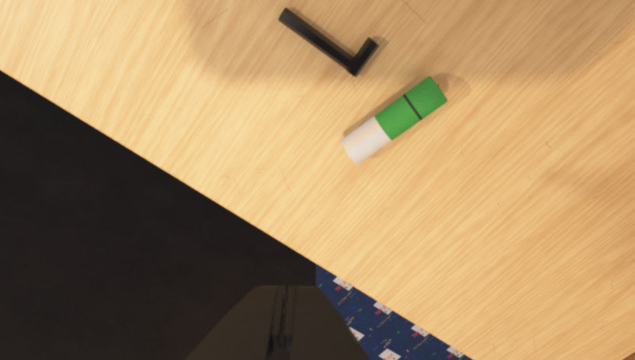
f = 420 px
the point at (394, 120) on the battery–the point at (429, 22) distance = 0.044 meters
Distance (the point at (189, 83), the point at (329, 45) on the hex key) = 0.068 meters
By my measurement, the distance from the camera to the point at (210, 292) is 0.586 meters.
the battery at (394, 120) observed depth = 0.184 meters
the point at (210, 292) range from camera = 0.586 meters
